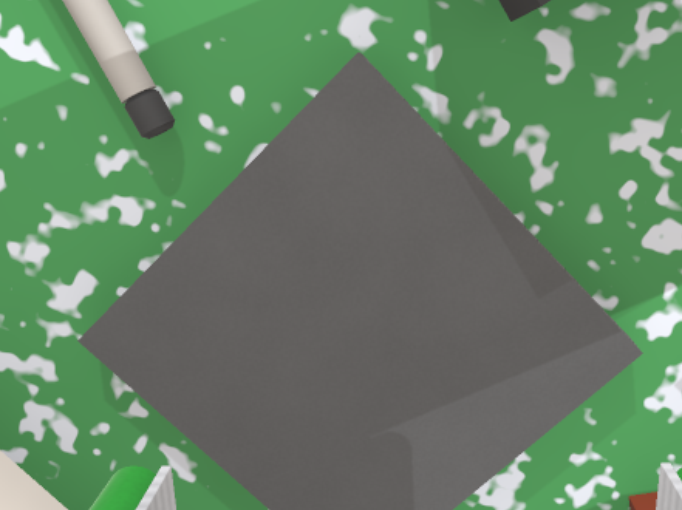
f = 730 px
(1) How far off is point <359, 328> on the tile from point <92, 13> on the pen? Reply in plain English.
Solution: About 82 mm.
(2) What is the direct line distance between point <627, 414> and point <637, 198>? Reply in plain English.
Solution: Straight line: 51 mm.
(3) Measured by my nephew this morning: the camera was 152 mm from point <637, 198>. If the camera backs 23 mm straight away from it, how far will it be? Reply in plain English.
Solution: That would be 175 mm.
